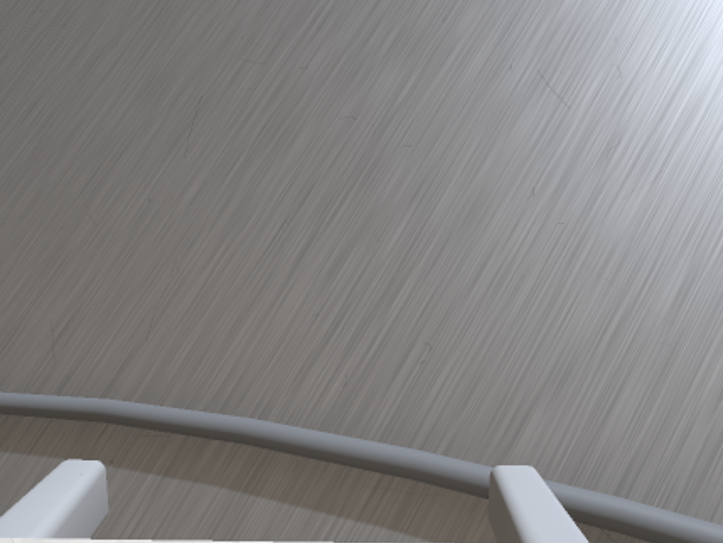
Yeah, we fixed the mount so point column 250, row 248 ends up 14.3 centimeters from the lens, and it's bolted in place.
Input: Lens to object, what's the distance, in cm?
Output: 14.3 centimeters.
